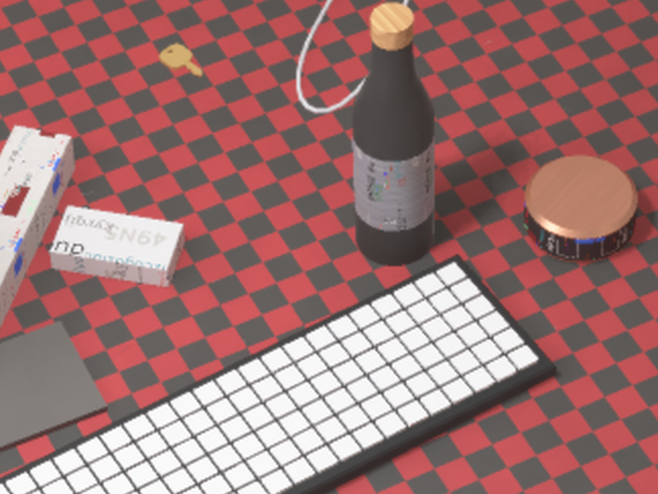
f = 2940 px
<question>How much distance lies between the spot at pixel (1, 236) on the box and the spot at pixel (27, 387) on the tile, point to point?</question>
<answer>about 0.13 meters</answer>
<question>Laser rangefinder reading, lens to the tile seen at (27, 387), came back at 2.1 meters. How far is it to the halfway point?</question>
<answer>1.05 meters</answer>
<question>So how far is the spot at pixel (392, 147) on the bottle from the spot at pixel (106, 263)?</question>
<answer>about 0.24 meters</answer>
